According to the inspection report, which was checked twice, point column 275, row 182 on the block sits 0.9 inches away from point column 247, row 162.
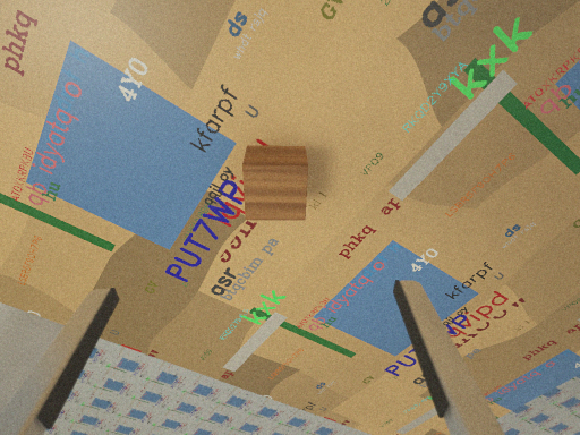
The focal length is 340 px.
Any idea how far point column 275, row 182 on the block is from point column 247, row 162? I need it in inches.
0.9 inches
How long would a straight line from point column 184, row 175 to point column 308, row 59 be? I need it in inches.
4.9 inches
